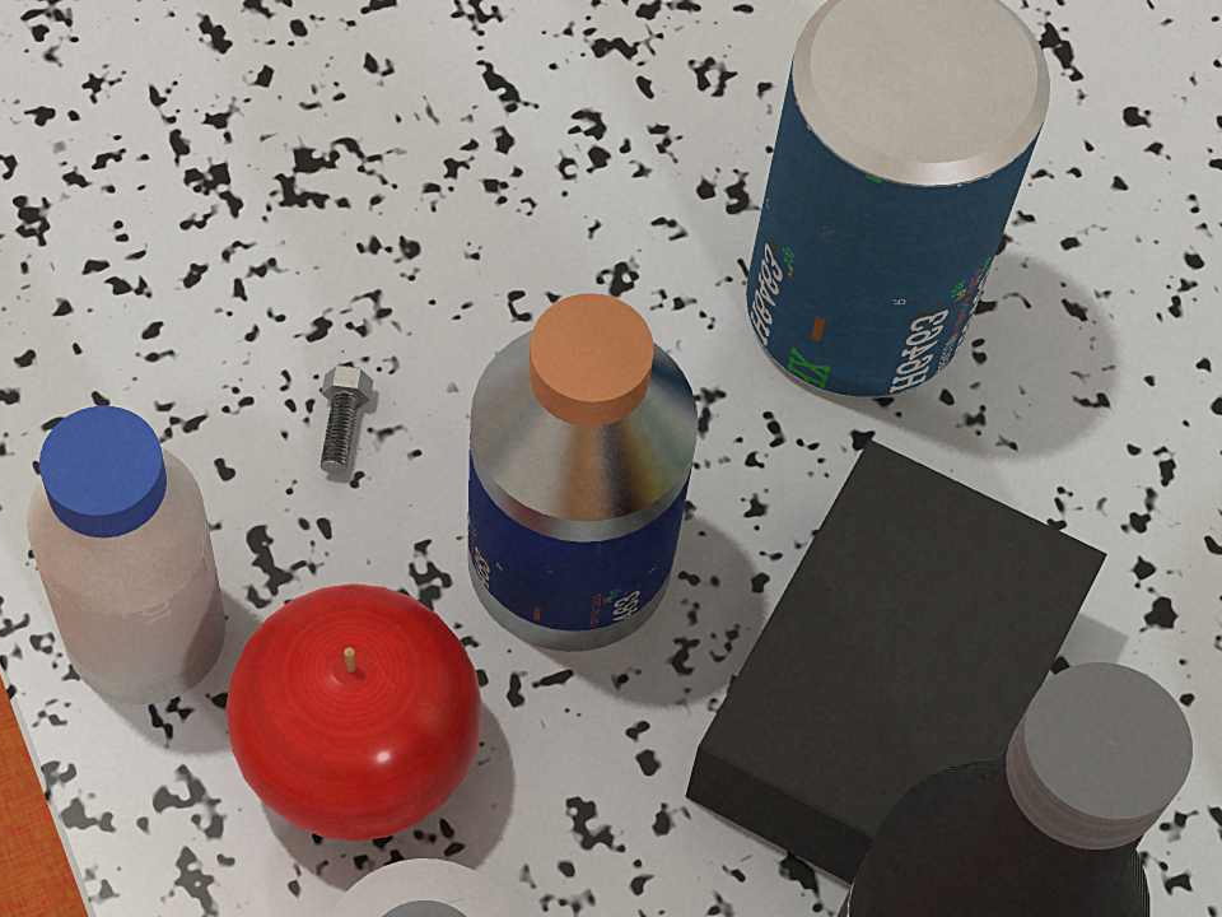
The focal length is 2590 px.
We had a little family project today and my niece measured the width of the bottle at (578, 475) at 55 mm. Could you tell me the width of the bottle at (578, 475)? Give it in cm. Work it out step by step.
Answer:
Actual size ≈ 5.5 cm (as stated)
No estimate is needed, so the answer is 5.5 cm.
